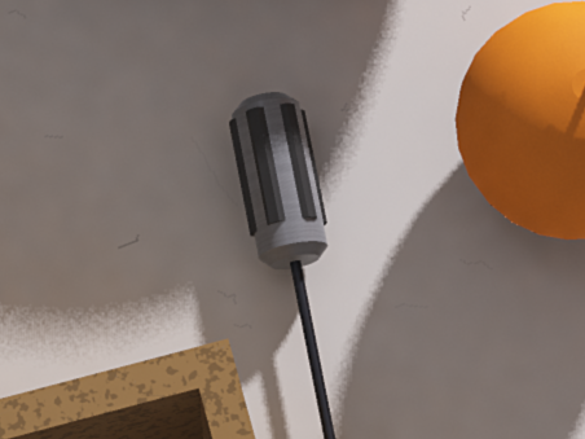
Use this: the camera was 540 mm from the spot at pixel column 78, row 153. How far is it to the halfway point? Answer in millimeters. That comes to 270 mm.
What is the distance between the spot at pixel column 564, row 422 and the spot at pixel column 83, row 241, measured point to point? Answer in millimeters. I get 110 mm.
